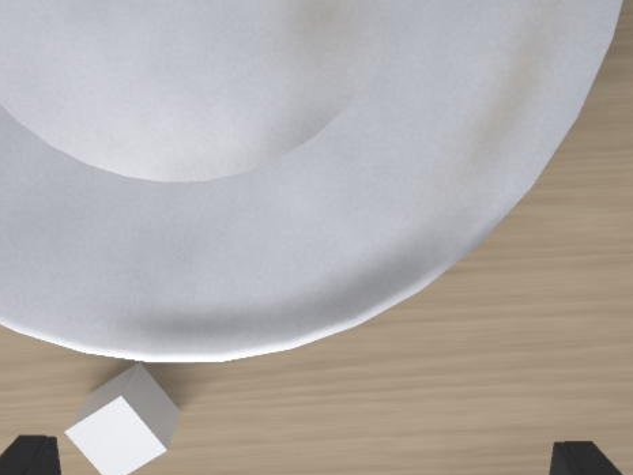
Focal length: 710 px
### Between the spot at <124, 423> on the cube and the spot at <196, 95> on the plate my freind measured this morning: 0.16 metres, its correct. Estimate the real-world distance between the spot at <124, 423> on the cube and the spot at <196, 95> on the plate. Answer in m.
The Euclidean distance from the spot at <124, 423> on the cube to the spot at <196, 95> on the plate measures 0.16 metres.

